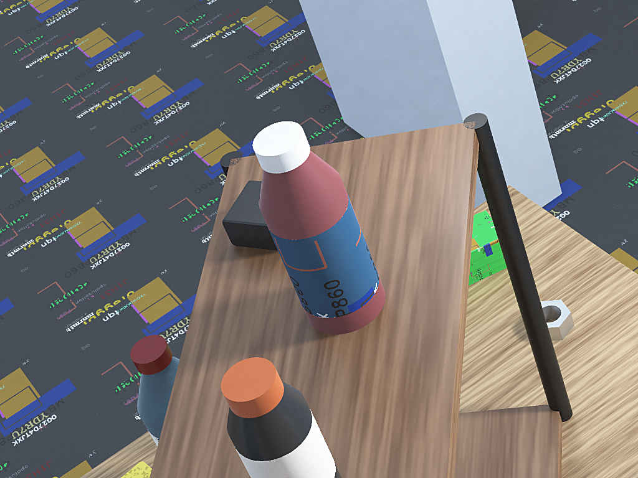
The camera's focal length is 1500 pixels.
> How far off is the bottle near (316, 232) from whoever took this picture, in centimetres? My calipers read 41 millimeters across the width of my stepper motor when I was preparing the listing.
The bottle near (316, 232) sits about 86 cm away.
